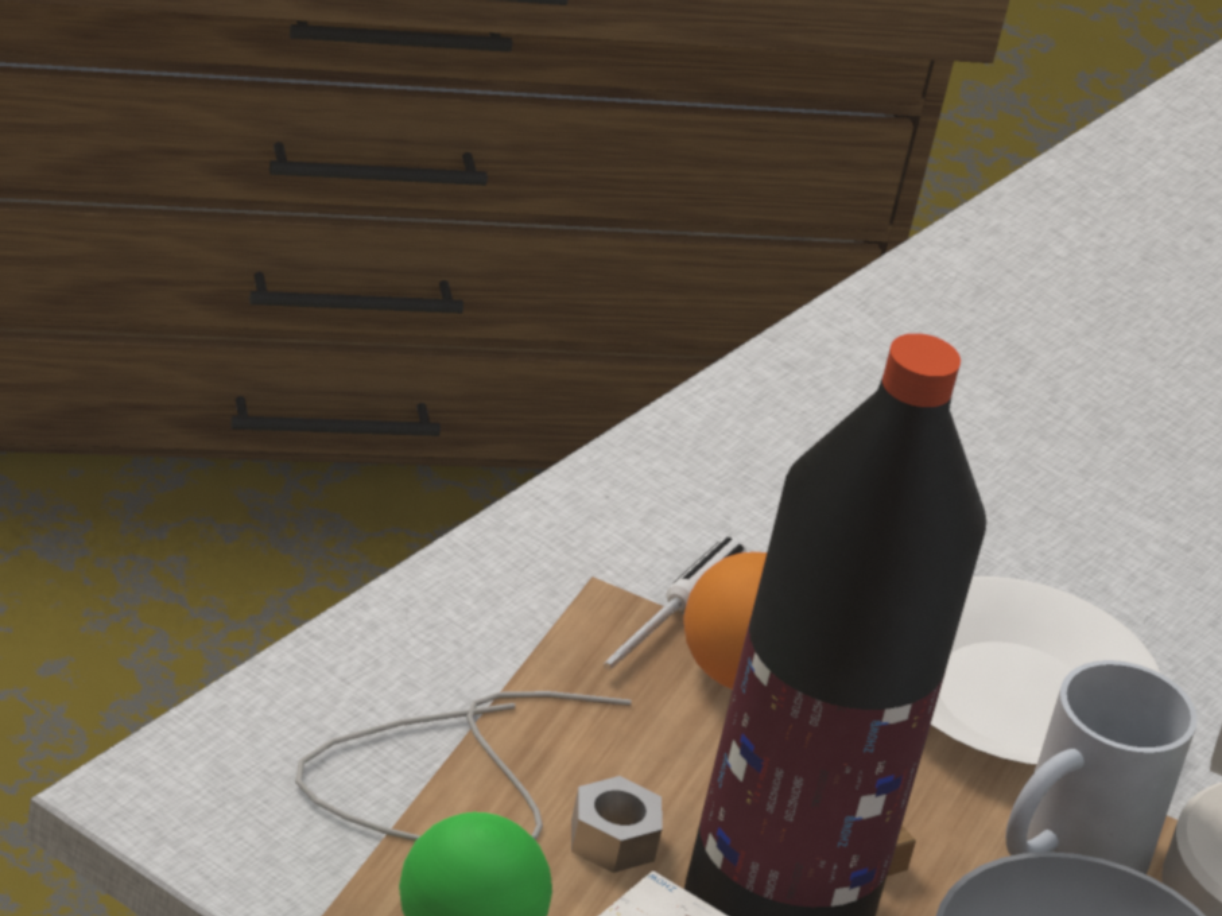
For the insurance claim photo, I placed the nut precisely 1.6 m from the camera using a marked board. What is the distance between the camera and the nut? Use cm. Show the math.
Distance from the camera ≈ 160.0 cm, as given
So the depth is 160.0 cm.
